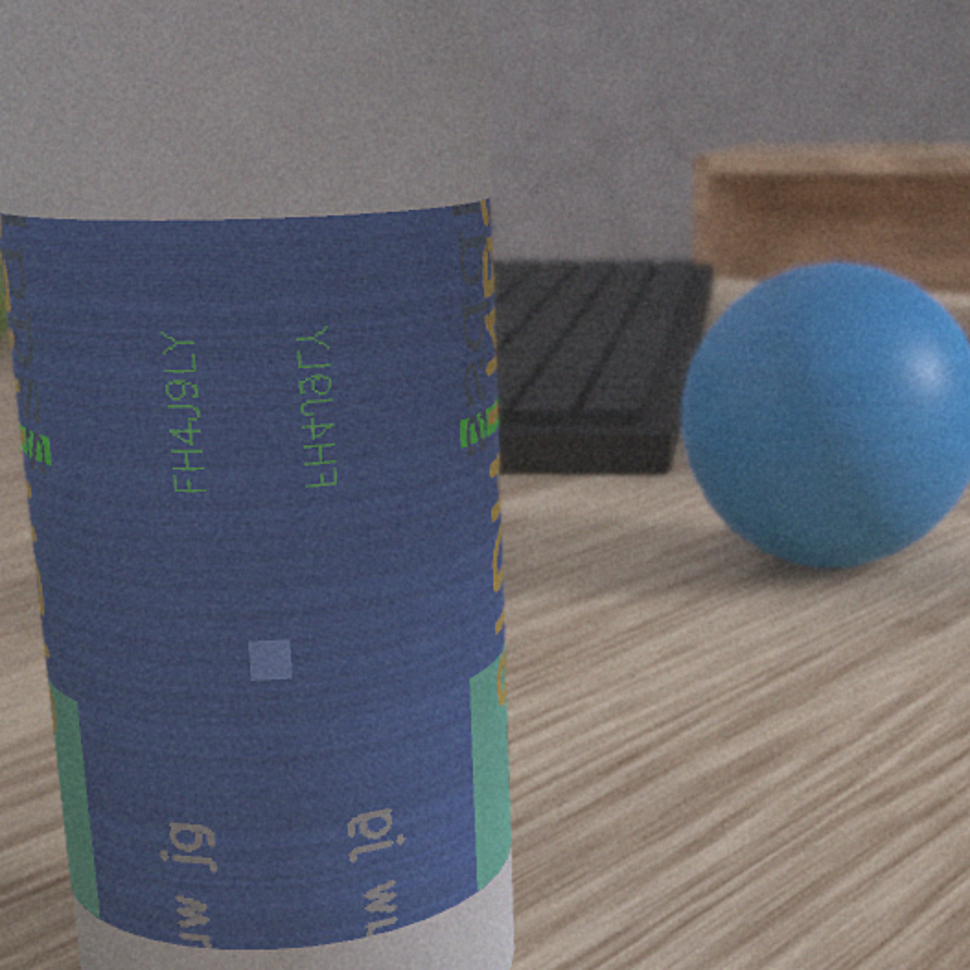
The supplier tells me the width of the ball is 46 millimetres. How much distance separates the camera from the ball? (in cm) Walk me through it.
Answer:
Physical size = 4.6 cm (your figure)
Endpoints: (725, 523), (941, 307)
Apparent size = sqrt((941 - 725)**2 + (523 - 307)**2) = 305 px
Focal length ~ 1810 px
Depth = focal length * physical size / apparent size = 1810 * 4.6 / 305 = 27.3 cm
